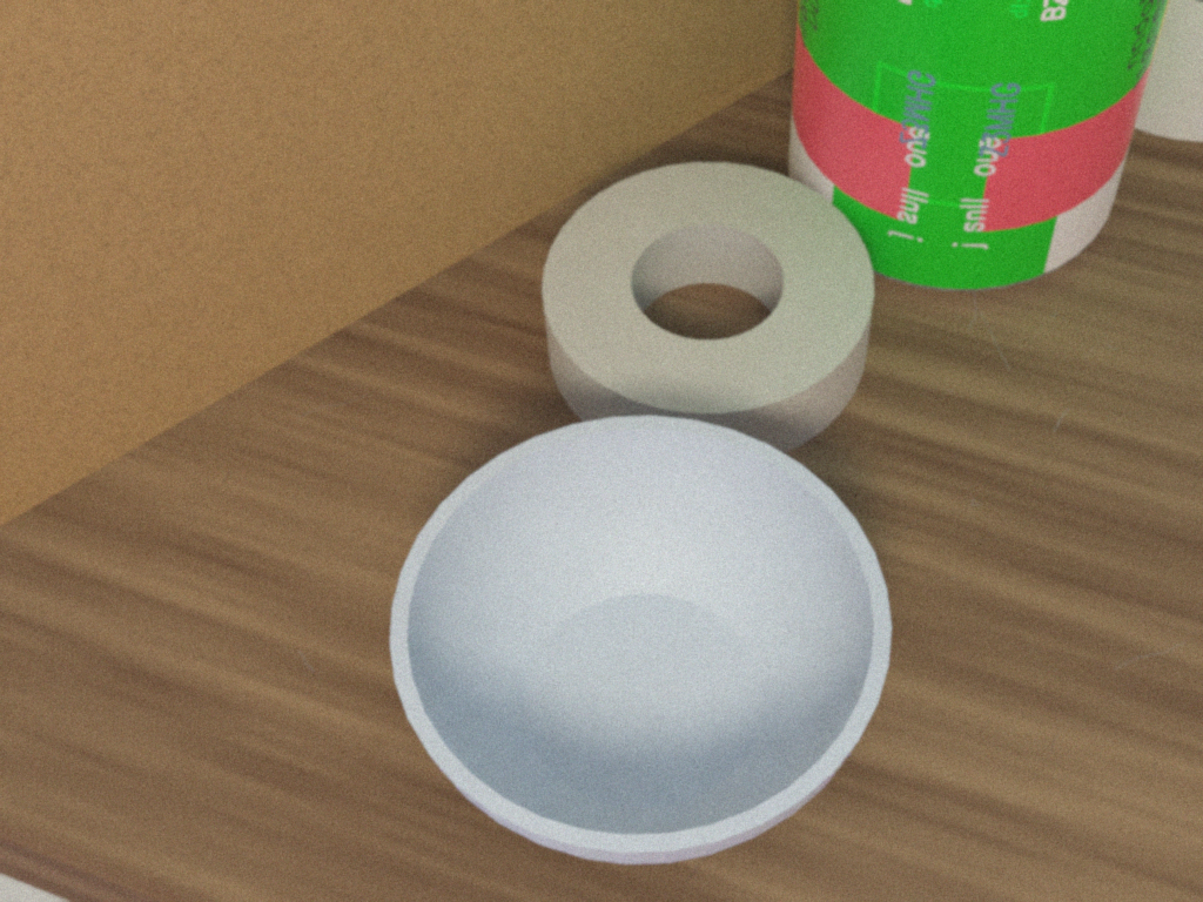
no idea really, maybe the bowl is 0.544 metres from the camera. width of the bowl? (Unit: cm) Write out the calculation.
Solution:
Distance ≈ 30.3 cm
Edge pixels: (423, 528), (855, 744)
Span in pixels = √((855 − 423)² + (744 − 528)²) = 483 px
Focal length ≈ 1760 px
True span = distance × span in pixels / focal length = 30.3 × 483 / 1760 = 8.3 cm
